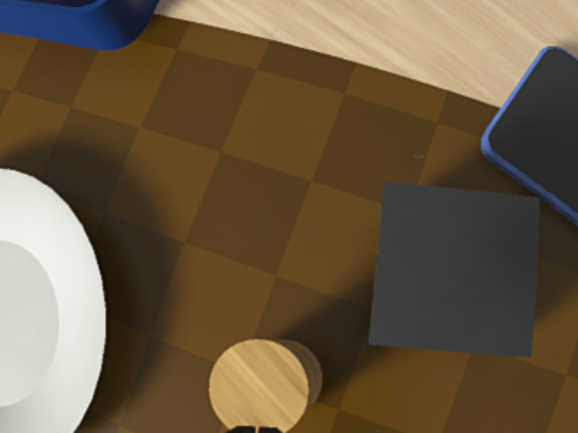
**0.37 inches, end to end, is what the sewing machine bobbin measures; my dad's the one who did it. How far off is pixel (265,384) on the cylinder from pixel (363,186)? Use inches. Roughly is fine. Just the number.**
4

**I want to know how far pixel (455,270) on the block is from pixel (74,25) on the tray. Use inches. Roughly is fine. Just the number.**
8

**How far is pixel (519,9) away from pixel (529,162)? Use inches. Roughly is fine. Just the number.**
3

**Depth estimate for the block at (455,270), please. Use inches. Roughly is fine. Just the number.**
7

